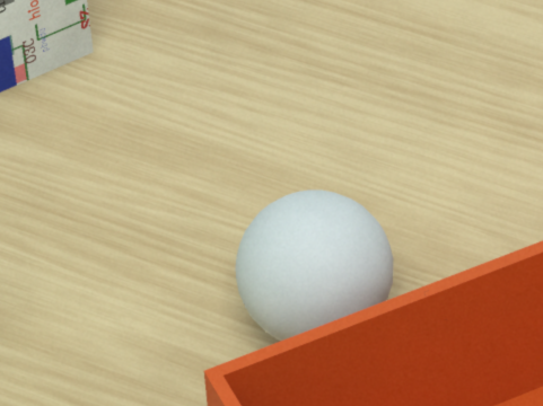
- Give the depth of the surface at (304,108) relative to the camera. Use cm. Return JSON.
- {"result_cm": 84}
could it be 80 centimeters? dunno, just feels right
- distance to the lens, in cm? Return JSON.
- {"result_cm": 84}
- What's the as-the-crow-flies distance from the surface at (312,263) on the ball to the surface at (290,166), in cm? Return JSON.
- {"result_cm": 8.4}
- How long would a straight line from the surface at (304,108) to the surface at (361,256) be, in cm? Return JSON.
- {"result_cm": 10.3}
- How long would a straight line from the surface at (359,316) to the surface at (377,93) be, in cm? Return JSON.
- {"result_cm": 15.2}
